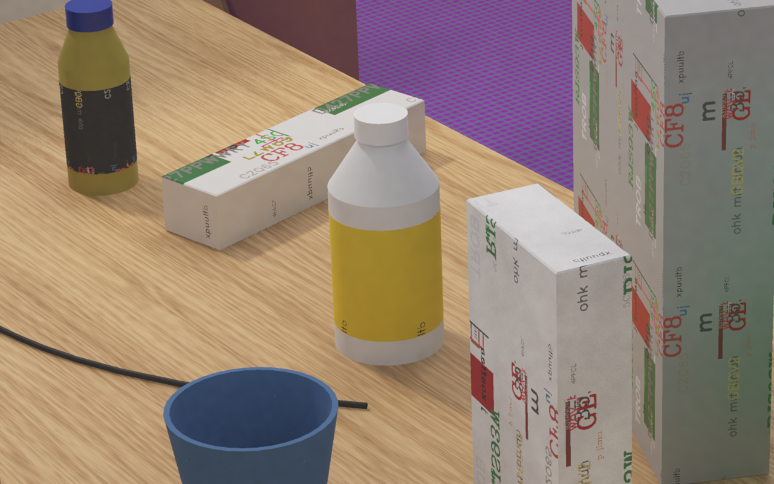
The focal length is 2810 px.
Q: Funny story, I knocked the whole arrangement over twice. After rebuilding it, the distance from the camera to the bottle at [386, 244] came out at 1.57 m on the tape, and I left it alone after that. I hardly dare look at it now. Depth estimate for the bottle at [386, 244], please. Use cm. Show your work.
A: Distance = 157.0 cm (from the question)
There's nothing to calculate: the depth is 157.0 cm.
